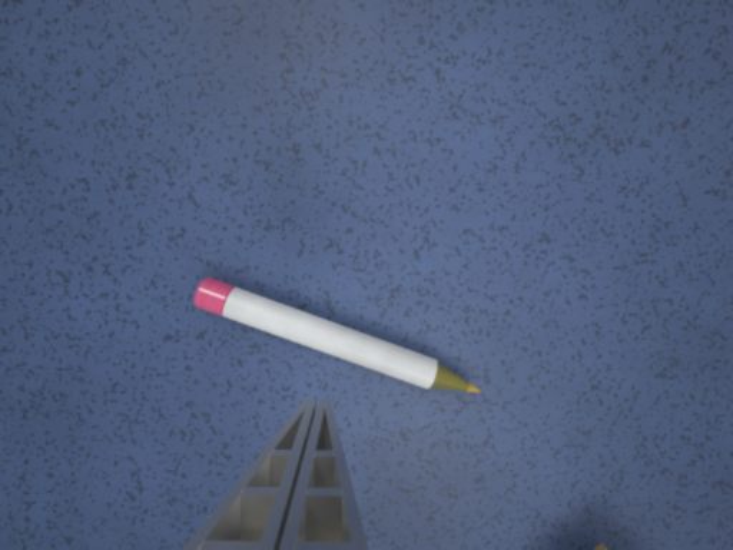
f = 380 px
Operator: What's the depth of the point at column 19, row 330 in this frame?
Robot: Around 0.189 metres
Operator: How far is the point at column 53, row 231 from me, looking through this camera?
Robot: Around 0.184 metres
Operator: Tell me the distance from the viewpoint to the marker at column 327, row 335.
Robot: Around 0.176 metres
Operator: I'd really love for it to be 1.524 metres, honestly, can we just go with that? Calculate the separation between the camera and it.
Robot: Around 0.176 metres
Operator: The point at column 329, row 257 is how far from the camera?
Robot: Around 0.187 metres
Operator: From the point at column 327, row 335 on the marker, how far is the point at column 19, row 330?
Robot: Around 0.156 metres
